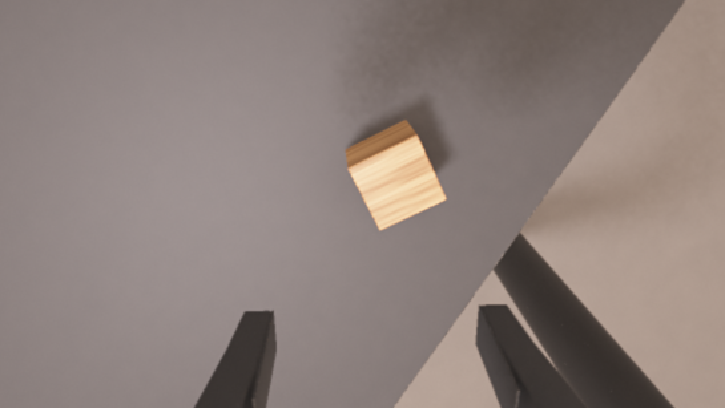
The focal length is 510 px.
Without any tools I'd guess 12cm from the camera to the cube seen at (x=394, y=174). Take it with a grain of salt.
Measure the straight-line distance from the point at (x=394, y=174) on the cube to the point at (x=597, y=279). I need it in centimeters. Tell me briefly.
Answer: approx 114cm
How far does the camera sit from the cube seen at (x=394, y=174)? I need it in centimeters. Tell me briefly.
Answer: Around 29cm.
